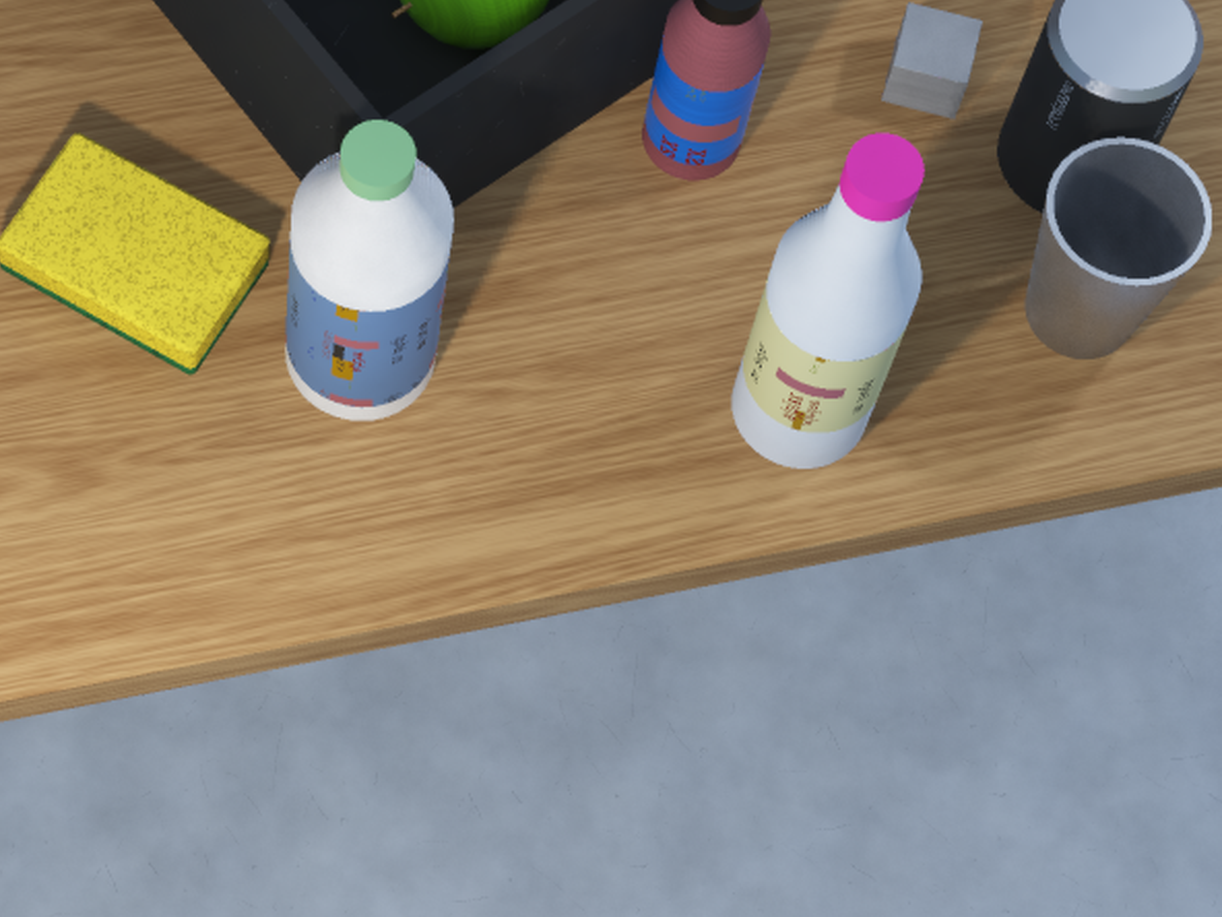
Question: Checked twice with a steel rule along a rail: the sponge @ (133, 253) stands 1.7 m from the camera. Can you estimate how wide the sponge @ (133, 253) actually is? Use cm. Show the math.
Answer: Depth = 170.0 cm, as given
Endpoints: (94, 321), (171, 184)
Size in the image = √((171 − 94)² + (321 − 184)²) = 157 px
Focal length ≈ 3730 px
Physical size = depth × size in the image / focal length = 170.0 × 157 / 3730 = 7.2 cm
